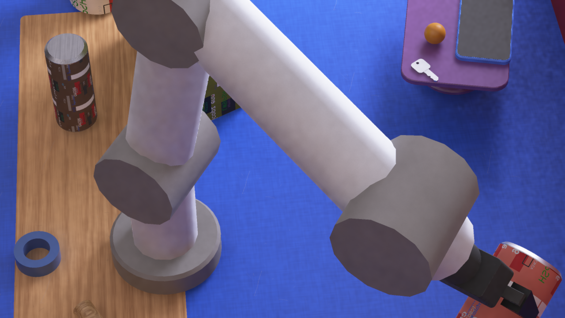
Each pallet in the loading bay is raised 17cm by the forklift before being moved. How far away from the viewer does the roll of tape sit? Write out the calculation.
True size ~ 5.3 cm
Edge pixels: (15, 258), (59, 249)
Size in the image = sqrt((59 - 15)**2 + (258 - 249)**2) = 45 px
Focal length ~ 1510 px
Distance from the camera = focal length * true size / size in the image = 1510 * 5.3 / 45 = 177.8 cm
